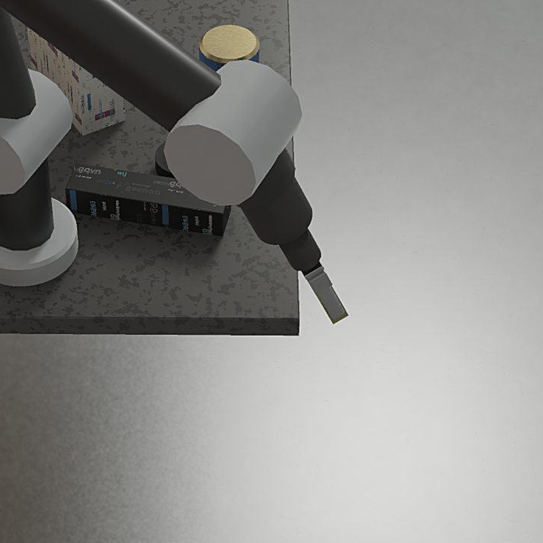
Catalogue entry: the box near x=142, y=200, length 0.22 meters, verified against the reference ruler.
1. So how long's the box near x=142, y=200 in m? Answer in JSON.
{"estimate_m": 0.22}
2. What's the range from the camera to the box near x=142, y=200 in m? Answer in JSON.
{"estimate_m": 2.25}
